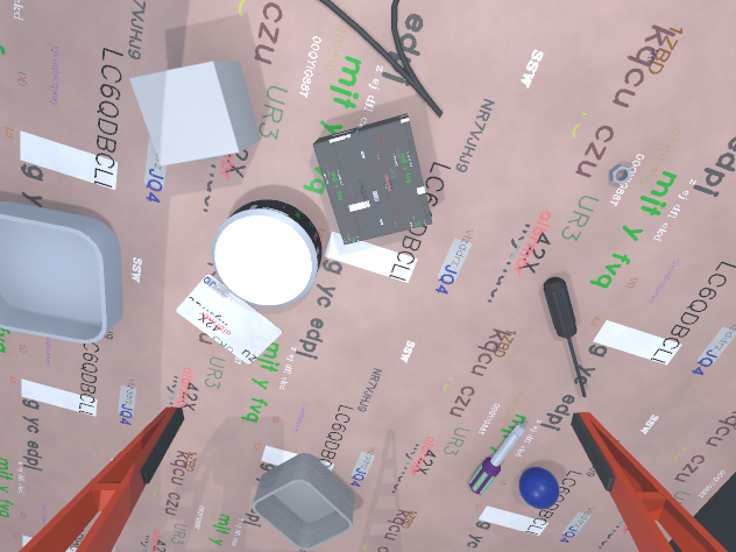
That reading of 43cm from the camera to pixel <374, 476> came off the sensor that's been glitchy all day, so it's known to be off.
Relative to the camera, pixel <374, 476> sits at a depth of 50.5cm.
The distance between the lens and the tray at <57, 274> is 41.3cm.
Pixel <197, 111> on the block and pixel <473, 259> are 23.9cm apart.
